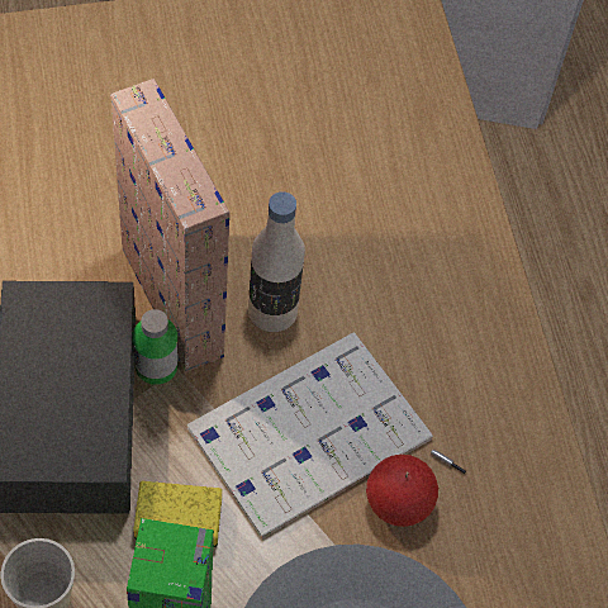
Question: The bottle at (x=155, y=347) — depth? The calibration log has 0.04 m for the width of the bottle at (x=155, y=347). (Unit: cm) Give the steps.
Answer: Physical span: about 4.0 cm (your figure)
Endpoints: (133, 347), (176, 347)
Span in pixels = 176 - 133 = 43 px
Focal length: about 1520 px
Distance = focal length * physical span / span in pixels = 1520 * 4.0 / 43 = 141.4 cm
